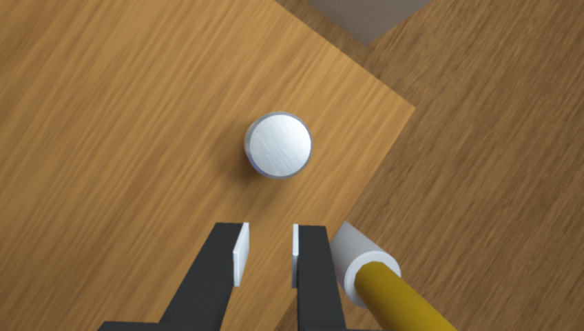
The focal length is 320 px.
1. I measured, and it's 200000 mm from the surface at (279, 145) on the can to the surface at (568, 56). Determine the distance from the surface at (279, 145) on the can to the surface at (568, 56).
200000 mm can't be right. It looks like about 1563 mm.
